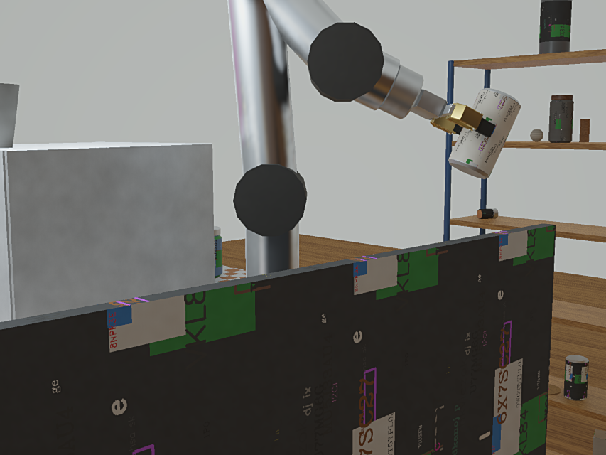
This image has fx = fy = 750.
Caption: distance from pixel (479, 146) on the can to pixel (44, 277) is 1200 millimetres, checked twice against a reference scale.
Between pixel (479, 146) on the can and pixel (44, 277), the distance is 1200 millimetres.
